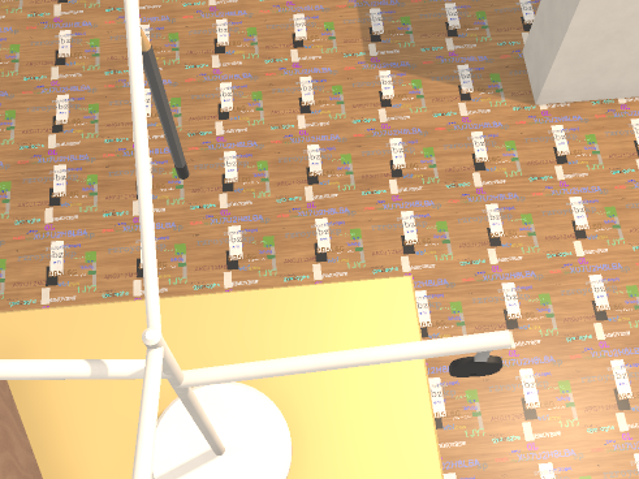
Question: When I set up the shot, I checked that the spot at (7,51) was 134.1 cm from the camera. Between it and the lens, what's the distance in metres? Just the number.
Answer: 1.341

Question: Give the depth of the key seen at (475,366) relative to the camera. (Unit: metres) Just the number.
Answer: 0.316

